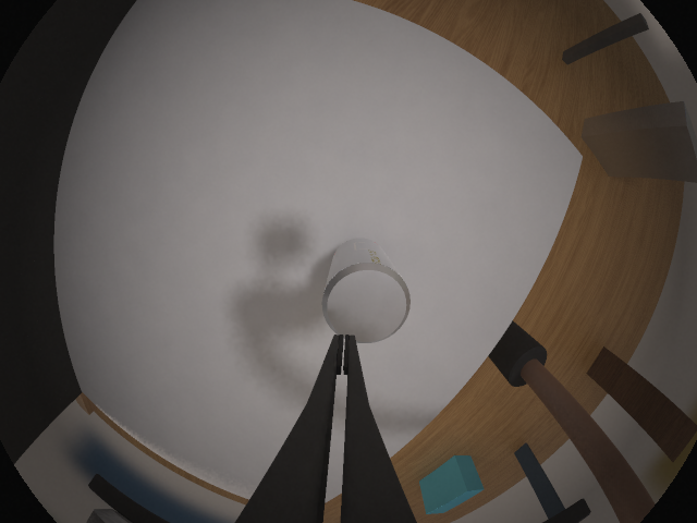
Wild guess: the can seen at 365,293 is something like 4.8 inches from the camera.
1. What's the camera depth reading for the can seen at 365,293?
6.7 inches
